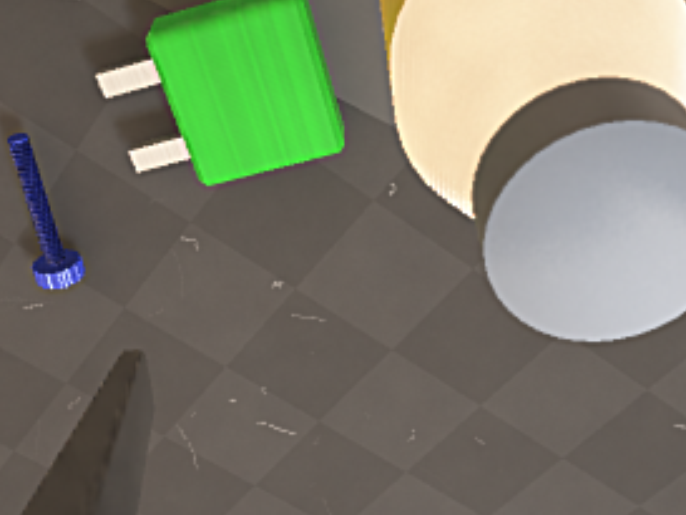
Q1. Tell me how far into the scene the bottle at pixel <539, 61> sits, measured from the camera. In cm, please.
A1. 13 cm.

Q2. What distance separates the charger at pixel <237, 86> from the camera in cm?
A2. 24.9 cm.

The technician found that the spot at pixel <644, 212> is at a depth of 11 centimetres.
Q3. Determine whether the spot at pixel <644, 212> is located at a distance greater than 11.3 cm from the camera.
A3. Nope.

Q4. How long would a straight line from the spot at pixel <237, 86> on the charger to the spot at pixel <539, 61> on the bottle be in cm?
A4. 12.3 cm.

